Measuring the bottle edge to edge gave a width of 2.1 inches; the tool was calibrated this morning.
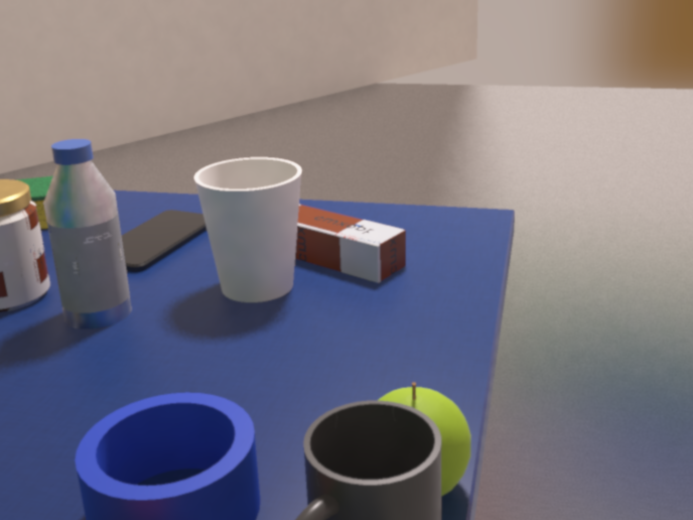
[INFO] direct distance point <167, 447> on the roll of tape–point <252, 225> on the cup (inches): 9
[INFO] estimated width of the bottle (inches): 2.1
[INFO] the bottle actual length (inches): 6.2
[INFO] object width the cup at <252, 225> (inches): 3
